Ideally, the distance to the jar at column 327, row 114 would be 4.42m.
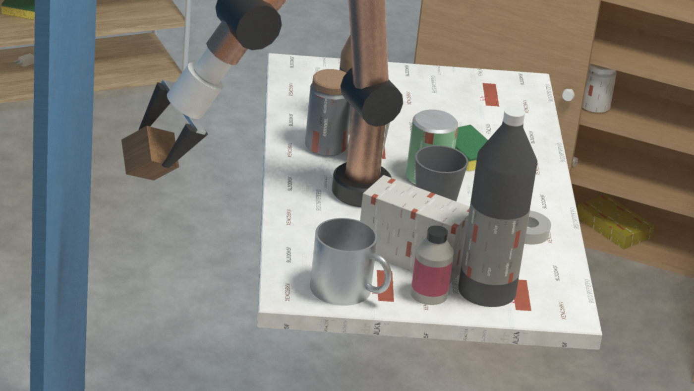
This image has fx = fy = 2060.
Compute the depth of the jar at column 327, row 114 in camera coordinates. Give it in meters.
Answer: 3.35
